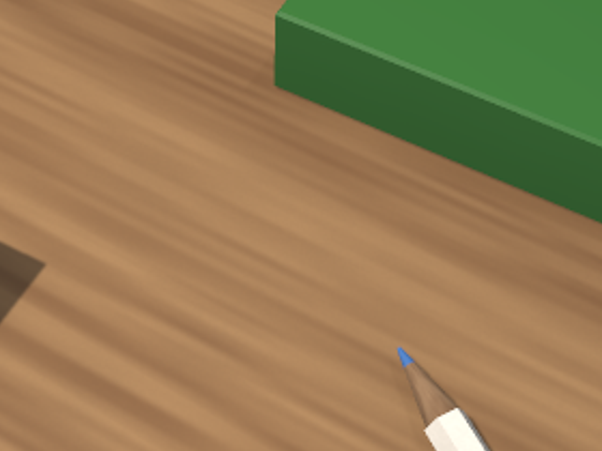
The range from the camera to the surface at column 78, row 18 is 239 mm.
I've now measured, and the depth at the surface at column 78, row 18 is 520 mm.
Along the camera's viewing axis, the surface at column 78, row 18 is 520 mm out.
